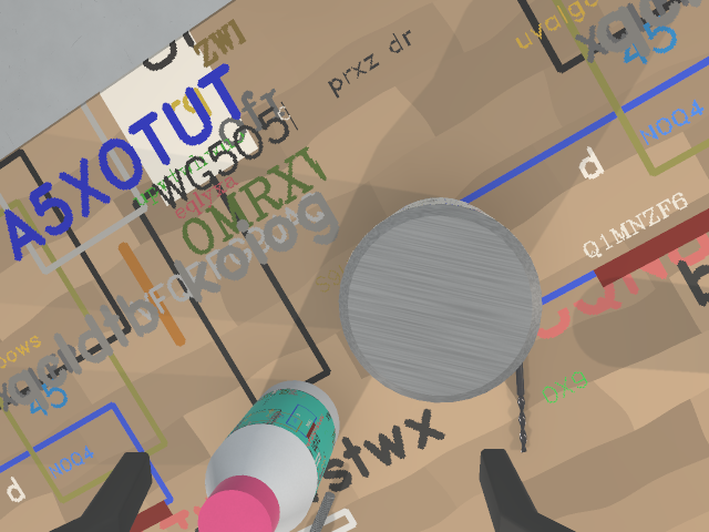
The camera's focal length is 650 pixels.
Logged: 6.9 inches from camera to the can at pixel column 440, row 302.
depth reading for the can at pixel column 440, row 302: 6.9 inches.
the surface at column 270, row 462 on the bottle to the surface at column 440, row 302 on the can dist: 3.1 inches.
